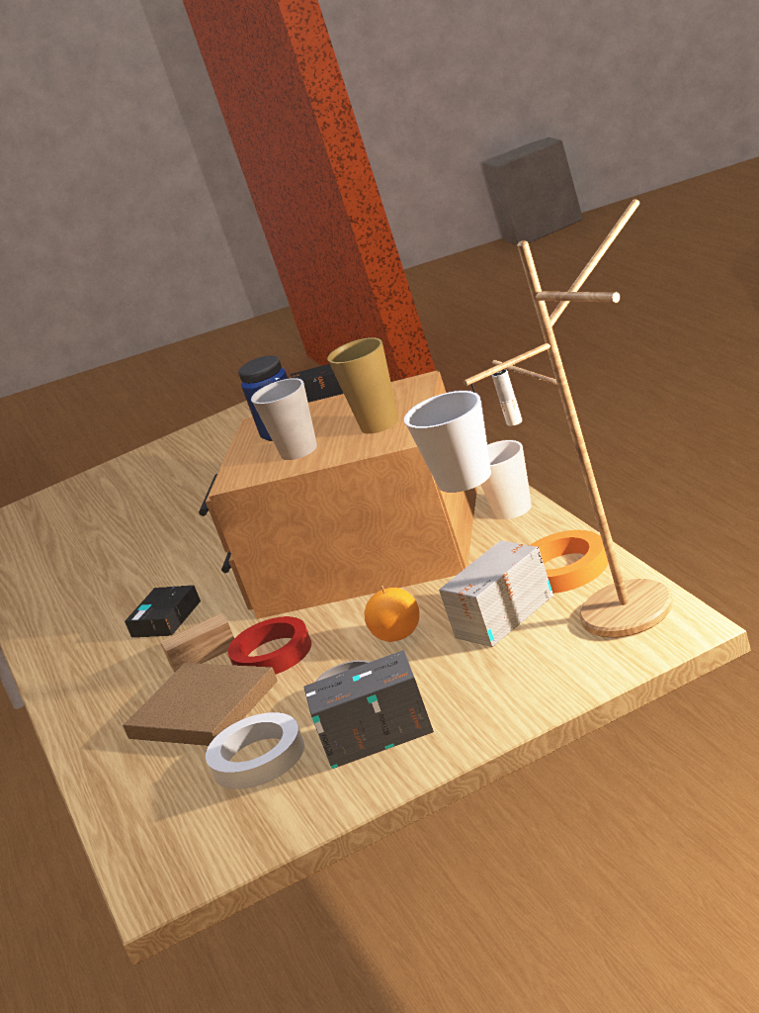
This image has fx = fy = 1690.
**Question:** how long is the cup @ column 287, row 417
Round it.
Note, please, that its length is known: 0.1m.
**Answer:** 0.1m.

